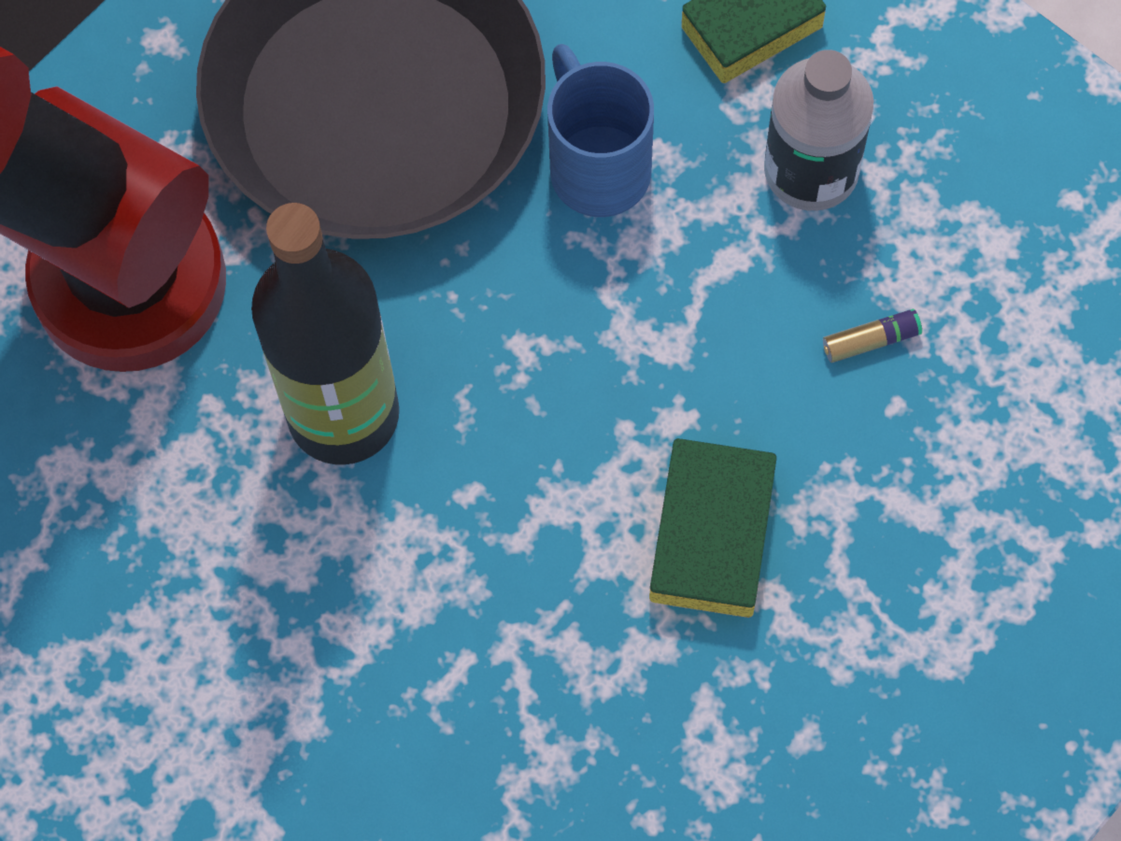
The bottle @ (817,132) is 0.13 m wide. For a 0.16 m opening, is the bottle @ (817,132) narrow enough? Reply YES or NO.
YES
